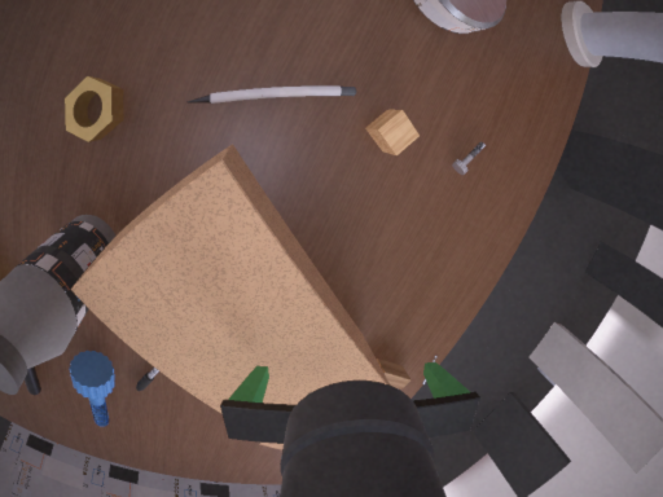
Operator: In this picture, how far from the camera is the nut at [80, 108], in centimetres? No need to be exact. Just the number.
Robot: 13
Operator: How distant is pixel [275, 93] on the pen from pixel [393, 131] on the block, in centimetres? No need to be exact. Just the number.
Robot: 8
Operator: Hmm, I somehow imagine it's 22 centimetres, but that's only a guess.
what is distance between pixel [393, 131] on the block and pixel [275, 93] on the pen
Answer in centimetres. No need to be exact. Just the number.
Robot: 8
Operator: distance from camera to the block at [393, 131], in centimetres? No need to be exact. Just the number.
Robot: 19
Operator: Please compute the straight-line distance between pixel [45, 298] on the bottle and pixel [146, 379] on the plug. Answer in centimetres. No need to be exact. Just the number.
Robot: 18
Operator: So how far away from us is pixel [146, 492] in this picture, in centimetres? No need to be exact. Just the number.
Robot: 33
